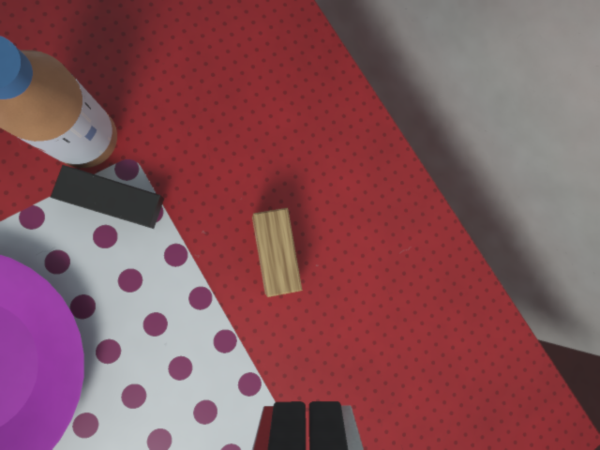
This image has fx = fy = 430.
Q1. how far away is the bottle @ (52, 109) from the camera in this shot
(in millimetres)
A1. 253 millimetres

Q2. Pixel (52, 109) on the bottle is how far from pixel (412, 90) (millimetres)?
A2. 417 millimetres

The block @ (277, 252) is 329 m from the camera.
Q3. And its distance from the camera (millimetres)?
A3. About 329 millimetres, going by the photo. Is 329 m a typo?

